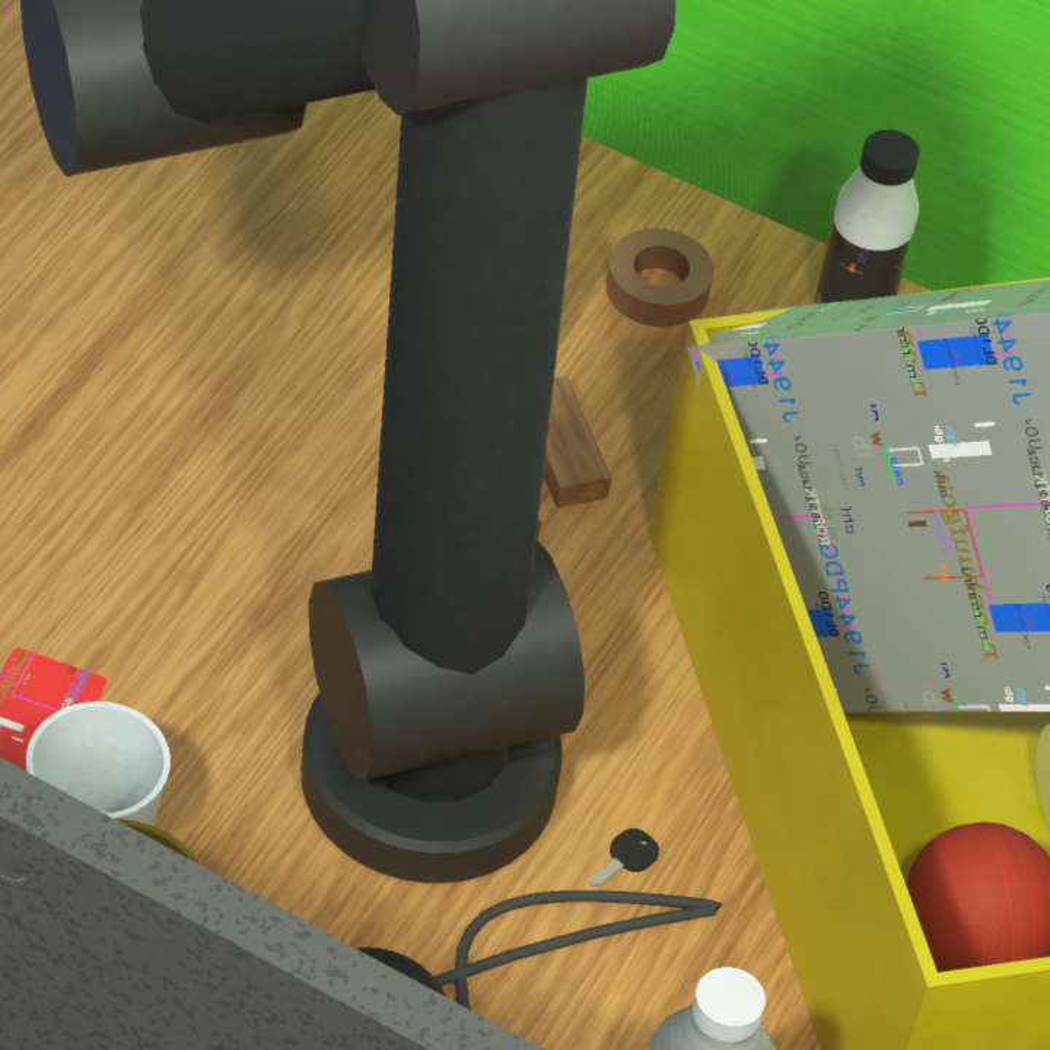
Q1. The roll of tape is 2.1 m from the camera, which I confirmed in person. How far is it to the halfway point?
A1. 1.05 m

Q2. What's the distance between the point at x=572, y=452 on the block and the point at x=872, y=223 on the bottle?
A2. around 0.2 m

